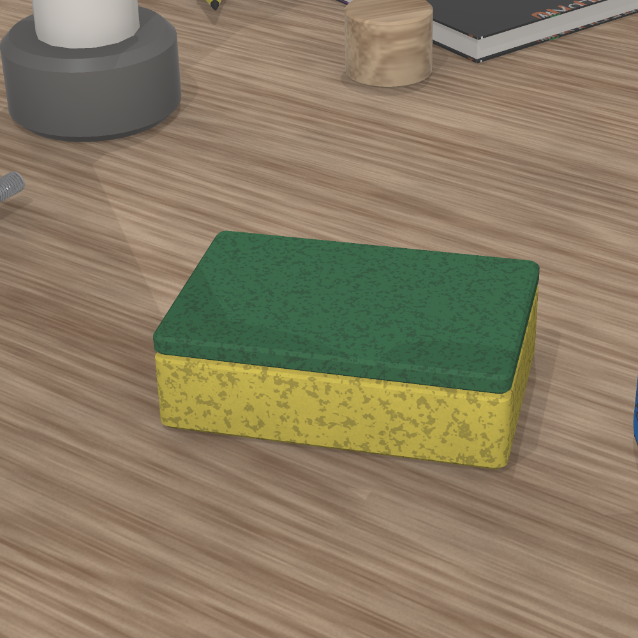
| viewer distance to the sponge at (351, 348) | 0.42 metres |
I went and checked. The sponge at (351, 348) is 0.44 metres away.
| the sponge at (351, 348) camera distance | 0.44 metres |
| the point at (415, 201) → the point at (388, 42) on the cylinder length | 0.11 metres |
